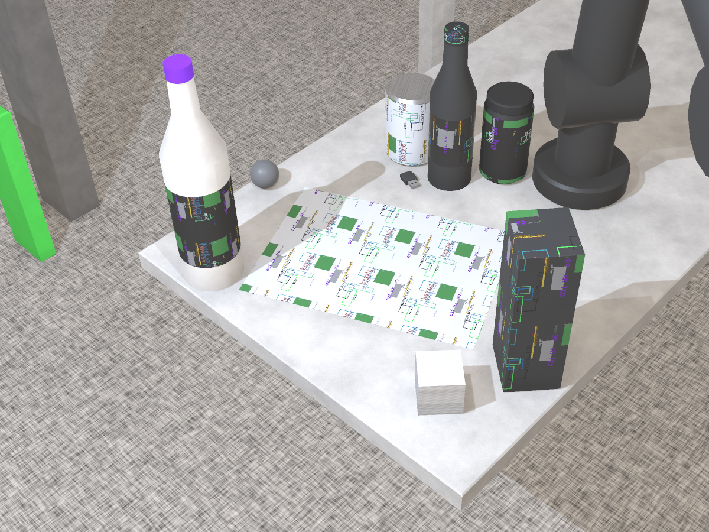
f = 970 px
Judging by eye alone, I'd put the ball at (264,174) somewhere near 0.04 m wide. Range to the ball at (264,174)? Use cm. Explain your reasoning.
Actual size: about 3.9 cm
Edges: (254, 163), (274, 184)
Size in pixels = sqrt((274 - 254)^2 + (184 - 163)^2) = 29 px
Distance from the camera = focal length * actual size / size in pixels = 970 * 3.9 / 29 = 130.4 cm
